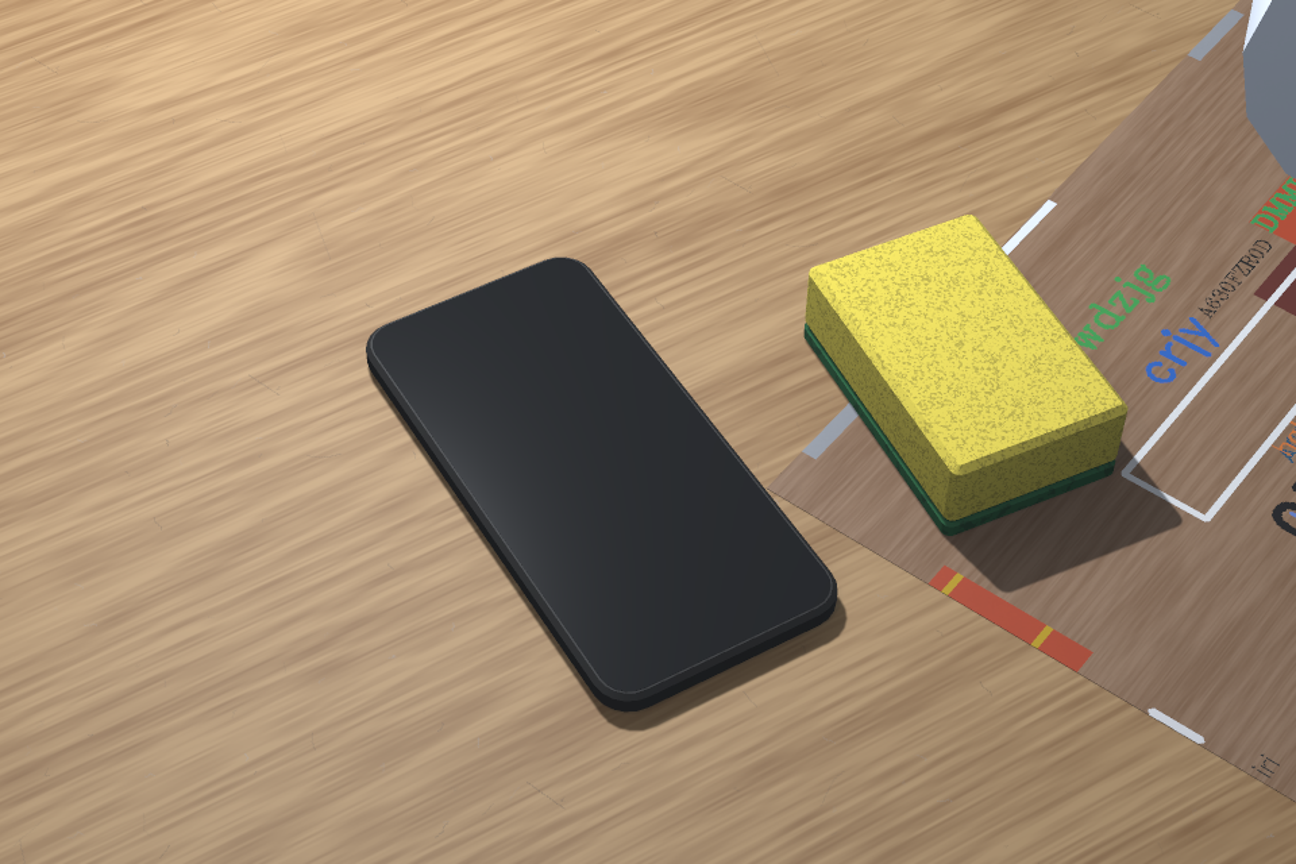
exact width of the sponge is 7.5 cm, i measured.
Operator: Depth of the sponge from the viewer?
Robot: 84.9 cm from the camera.
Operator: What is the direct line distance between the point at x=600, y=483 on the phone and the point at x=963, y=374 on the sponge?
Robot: I get 12.9 cm.
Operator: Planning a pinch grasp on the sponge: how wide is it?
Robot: 7.5 cm, as you mentioned.
